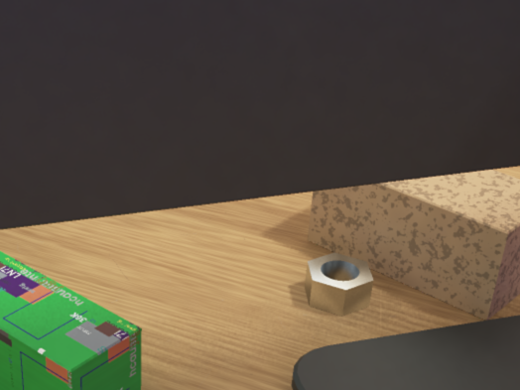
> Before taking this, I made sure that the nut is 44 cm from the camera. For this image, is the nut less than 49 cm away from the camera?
yes
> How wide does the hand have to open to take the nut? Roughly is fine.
3 cm
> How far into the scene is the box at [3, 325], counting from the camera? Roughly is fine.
38 cm
